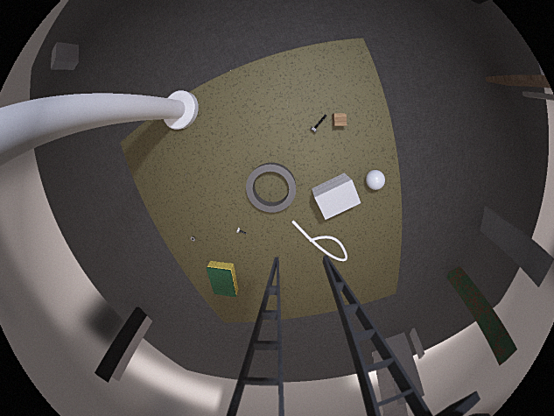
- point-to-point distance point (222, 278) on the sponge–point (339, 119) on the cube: 19.4 inches
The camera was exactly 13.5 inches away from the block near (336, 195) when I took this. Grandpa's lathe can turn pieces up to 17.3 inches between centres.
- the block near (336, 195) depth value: 13.5 inches
